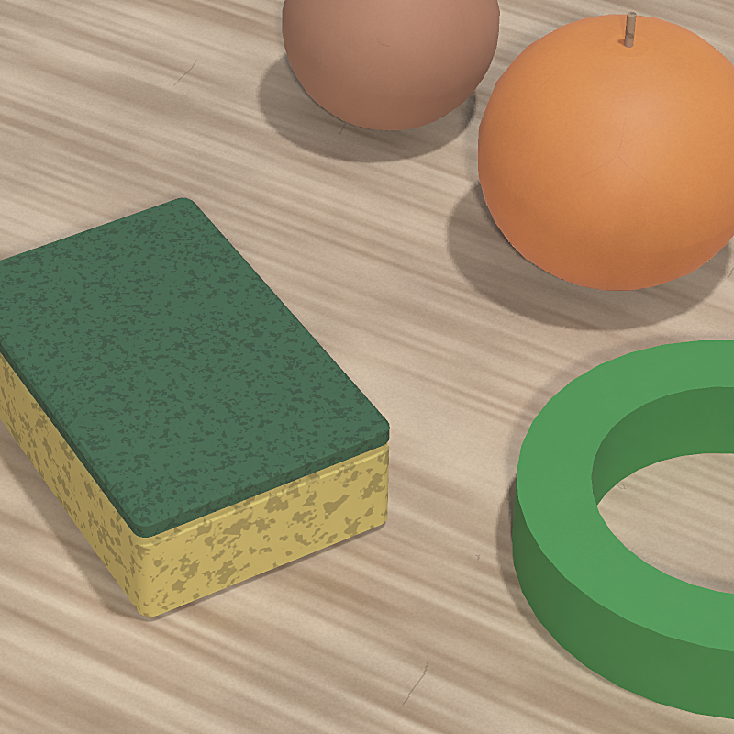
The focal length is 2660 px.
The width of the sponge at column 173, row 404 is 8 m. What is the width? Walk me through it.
8 m can't be right, so I'll go by the picture.
Depth ≈ 70.8 cm
Endpoints: (49, 486), (292, 313)
Apparent size = √((292 − 49)² + (486 − 313)²) = 298 px
Physical size = depth × apparent size / focal length = 70.8 × 298 / 2660 = 7.9 cm
